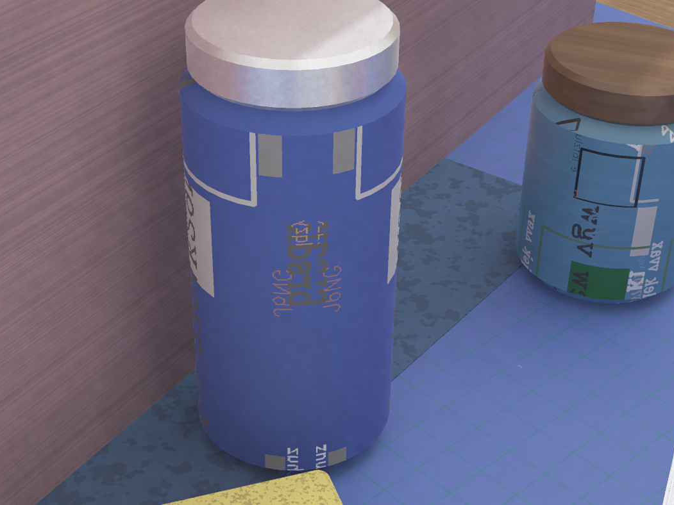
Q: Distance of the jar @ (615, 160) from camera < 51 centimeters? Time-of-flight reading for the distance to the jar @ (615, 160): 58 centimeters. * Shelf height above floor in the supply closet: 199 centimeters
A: no
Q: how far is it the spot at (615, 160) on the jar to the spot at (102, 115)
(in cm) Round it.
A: approx. 25 centimeters
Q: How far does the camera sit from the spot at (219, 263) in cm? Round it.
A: approx. 47 centimeters
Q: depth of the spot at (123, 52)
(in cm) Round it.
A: approx. 47 centimeters
